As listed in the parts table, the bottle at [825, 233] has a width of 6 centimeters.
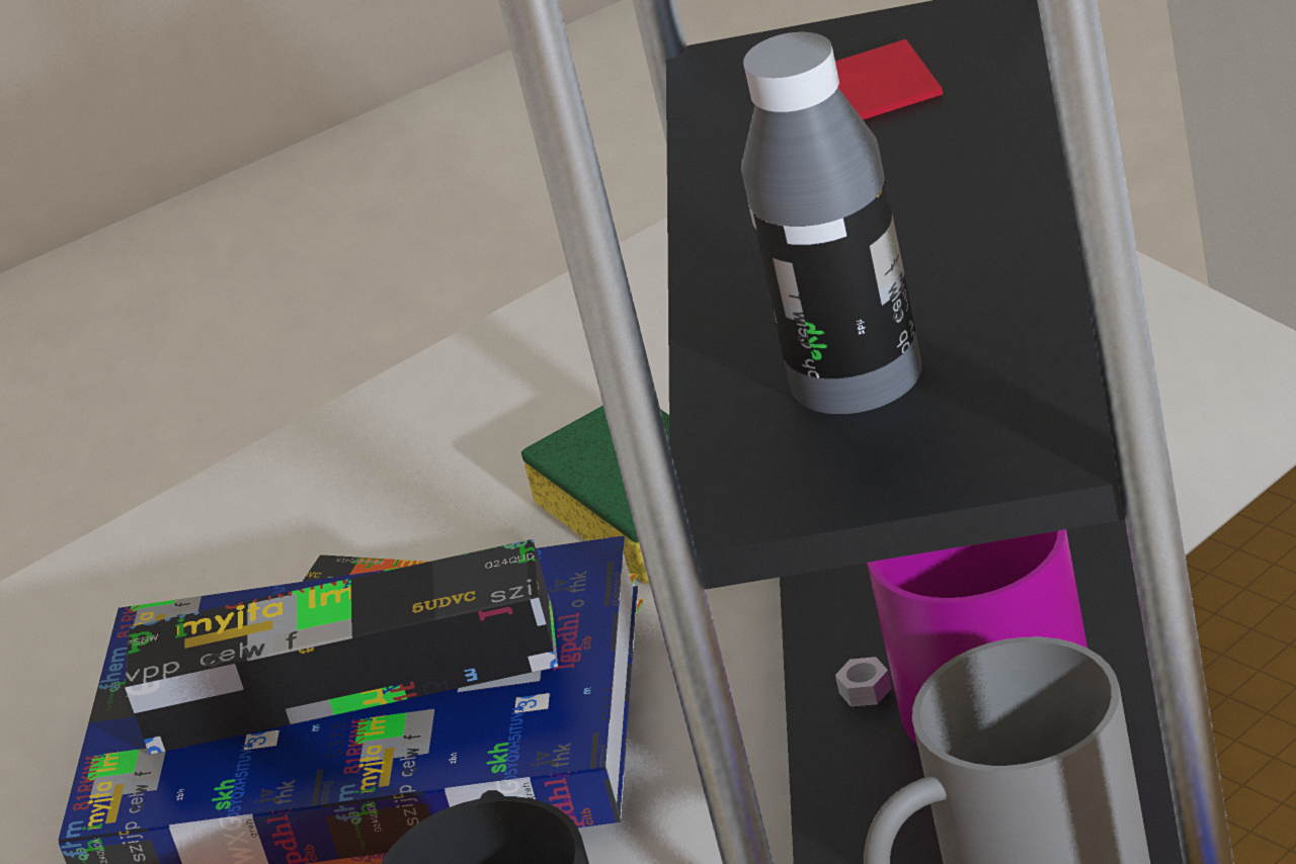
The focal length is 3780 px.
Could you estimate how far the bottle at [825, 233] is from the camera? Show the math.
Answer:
Physical size = 6.0 cm (from the question)
Edges: (756, 236), (890, 209)
Apparent size = √((890 − 756)² + (236 − 209)²) = 137 px
Depth = focal length × physical size ÷ apparent size = 3780 × 6.0 ÷ 137 = 165.5 cm
